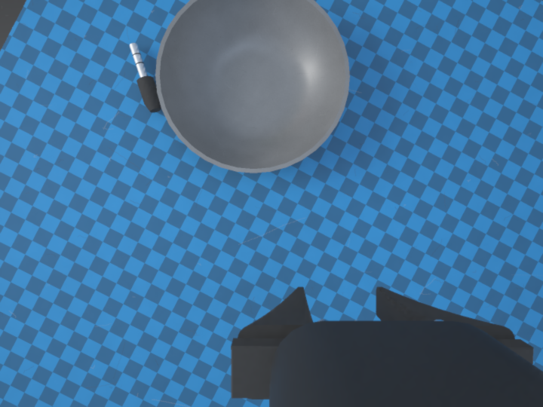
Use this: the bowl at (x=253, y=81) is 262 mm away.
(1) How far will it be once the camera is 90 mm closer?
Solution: 172 mm
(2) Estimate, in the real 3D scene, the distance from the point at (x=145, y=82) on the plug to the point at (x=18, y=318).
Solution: 221 mm
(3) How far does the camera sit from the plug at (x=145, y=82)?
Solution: 251 mm
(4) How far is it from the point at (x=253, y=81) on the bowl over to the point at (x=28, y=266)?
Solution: 241 mm
